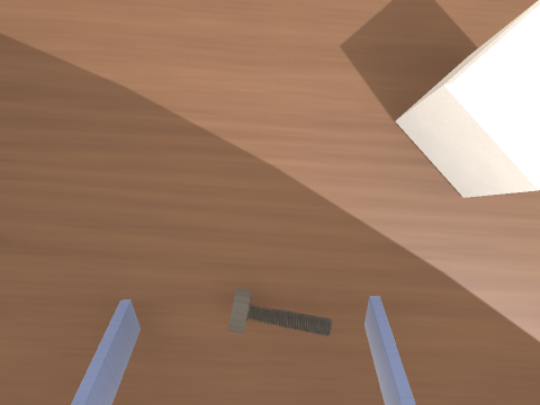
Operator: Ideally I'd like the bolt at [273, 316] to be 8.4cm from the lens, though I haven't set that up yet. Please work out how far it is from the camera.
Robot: 11.7cm
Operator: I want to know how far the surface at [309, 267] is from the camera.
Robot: 12.7cm
